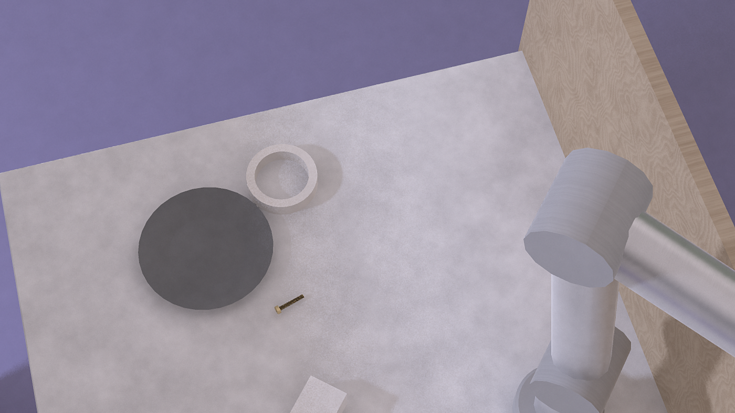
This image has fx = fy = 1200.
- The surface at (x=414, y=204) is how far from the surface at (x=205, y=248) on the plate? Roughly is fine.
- Straight line: 30 cm.
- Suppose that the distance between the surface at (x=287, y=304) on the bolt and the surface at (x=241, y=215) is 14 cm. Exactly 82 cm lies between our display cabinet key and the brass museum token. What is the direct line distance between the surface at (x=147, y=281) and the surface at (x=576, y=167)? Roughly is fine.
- 70 cm
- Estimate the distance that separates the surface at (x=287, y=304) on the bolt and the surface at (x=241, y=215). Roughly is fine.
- 14 cm
